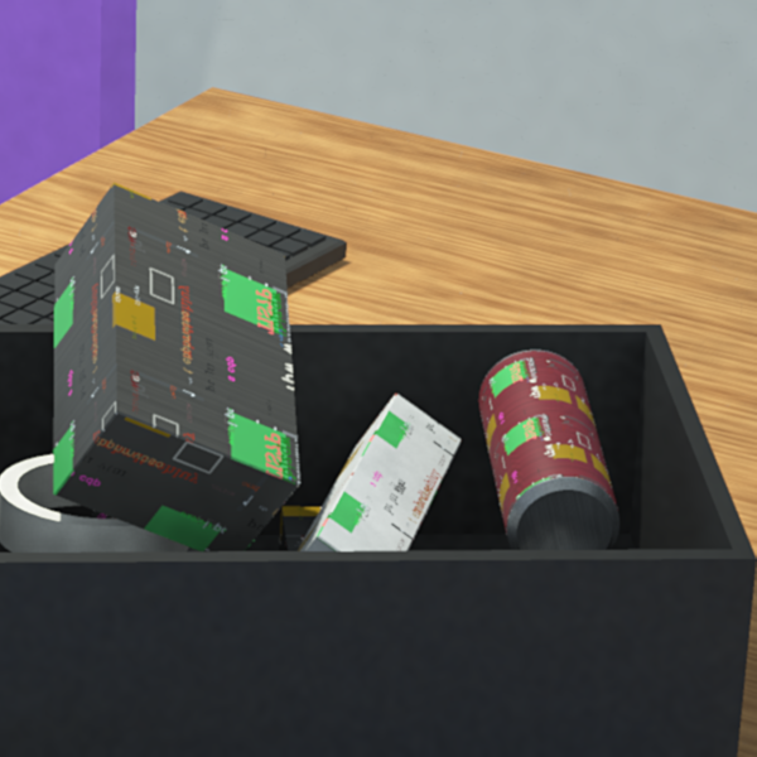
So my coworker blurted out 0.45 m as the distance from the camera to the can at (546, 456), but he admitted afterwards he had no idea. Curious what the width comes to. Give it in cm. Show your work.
Distance ≈ 170.4 cm
Edge pixels: (492, 466), (598, 443)
Apparent span = √((598 − 492)² + (466 − 443)²) = 108 px
Focal length ≈ 3570 px
Actual span = distance × apparent span ÷ focal length = 170.4 × 108 ÷ 3570 = 5.2 cm
